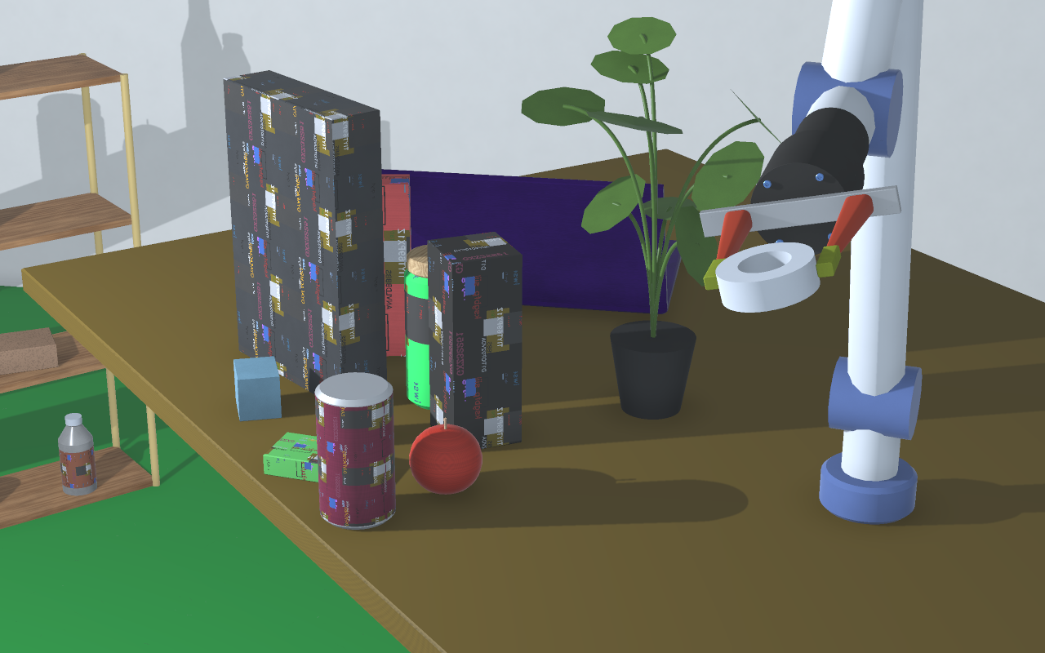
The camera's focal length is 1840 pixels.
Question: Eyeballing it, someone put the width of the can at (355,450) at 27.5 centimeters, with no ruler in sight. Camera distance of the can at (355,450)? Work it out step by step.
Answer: True span: about 6.4 cm
Endpoints: (318, 451), (394, 450)
Span in pixels = sqrt((394 - 318)^2 + (451 - 450)^2) = 76 px
Depth = focal length * true span / span in pixels = 1840 * 6.4 / 76 = 154.9 cm
